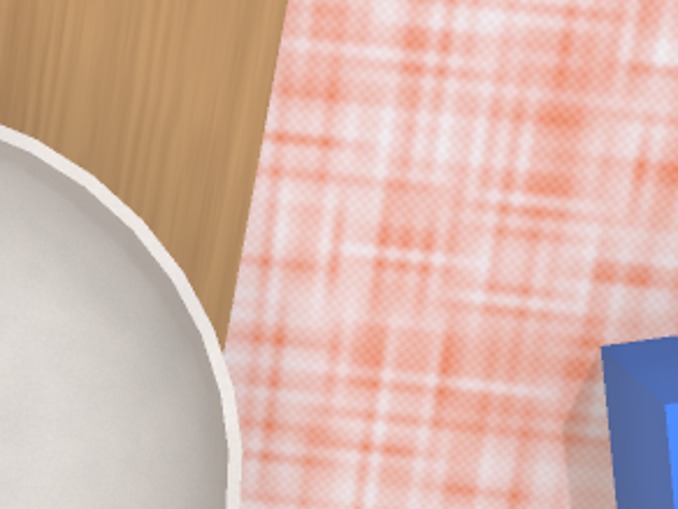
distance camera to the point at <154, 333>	0.261 m.
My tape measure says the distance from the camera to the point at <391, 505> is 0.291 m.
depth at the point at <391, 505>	0.291 m.
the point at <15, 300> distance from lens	0.271 m.
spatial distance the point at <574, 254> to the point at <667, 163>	0.03 m.
